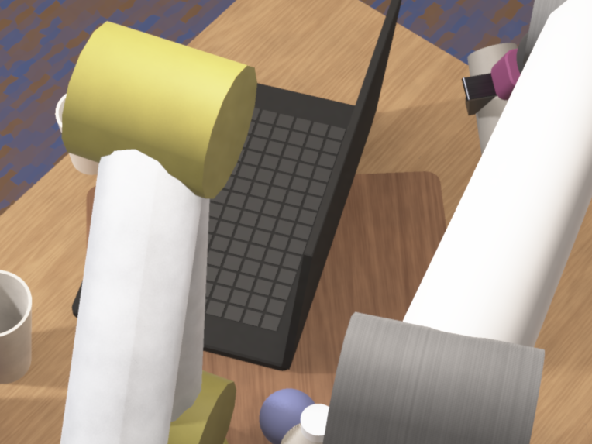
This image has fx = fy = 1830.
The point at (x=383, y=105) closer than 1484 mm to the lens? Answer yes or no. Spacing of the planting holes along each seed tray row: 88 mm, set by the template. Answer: No.
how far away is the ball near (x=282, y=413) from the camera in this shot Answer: Approx. 1699 mm.
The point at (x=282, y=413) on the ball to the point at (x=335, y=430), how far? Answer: Approx. 639 mm.
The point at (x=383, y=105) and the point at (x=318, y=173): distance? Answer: Approx. 125 mm.
